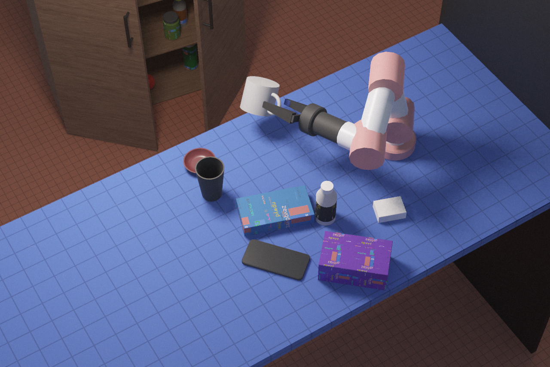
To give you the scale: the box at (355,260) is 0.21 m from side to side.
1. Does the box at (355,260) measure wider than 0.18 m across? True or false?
True.
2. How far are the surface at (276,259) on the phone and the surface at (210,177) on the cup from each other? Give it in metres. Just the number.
0.37
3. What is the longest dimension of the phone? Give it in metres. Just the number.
0.2
